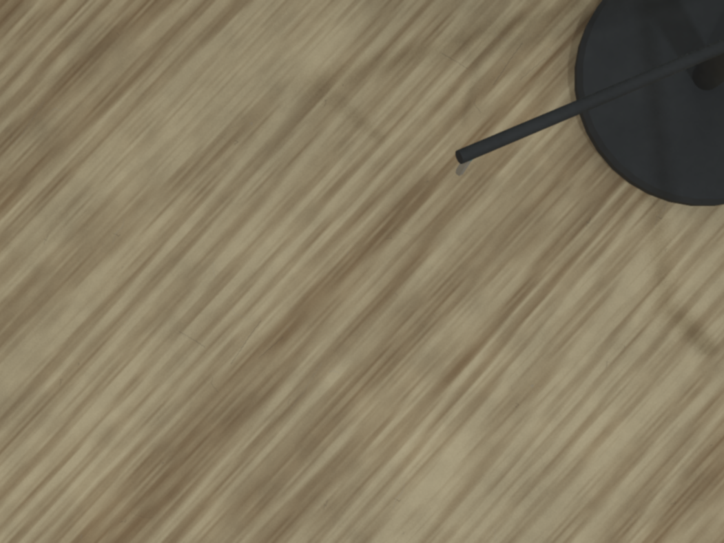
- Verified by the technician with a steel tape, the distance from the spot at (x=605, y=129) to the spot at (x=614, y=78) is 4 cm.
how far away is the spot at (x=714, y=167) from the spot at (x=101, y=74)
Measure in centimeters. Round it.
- 48 cm
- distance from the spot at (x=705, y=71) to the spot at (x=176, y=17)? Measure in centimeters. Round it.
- It comes to 41 cm.
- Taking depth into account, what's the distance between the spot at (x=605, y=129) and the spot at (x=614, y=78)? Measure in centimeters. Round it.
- 4 cm, as you mentioned.
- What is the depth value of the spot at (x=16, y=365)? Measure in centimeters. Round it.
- It's 89 cm away.
